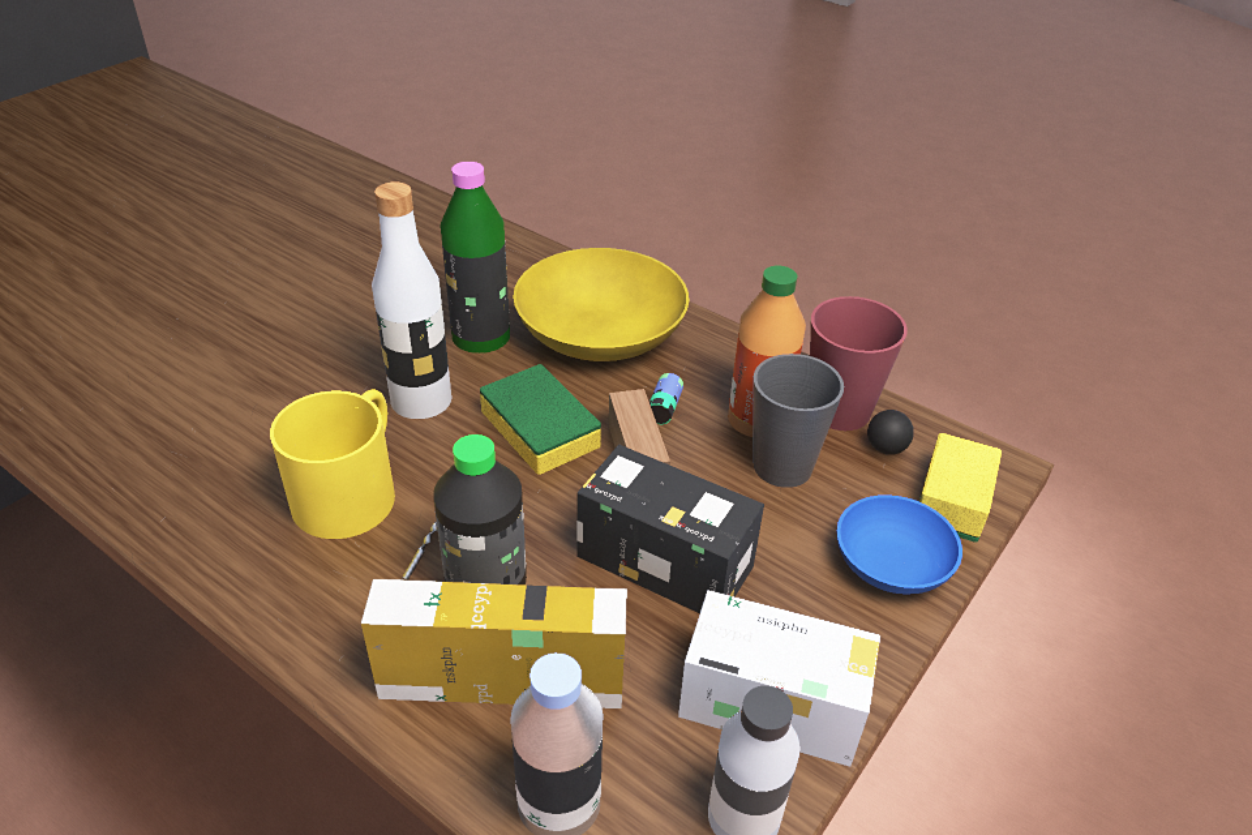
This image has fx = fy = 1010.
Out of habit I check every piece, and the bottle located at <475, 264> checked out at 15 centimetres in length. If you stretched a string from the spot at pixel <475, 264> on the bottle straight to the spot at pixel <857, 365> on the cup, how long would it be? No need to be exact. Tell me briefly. 28 centimetres
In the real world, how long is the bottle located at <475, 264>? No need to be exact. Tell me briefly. 15 centimetres end to end.
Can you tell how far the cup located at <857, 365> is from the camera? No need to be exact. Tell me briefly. Depth: 68 centimetres.
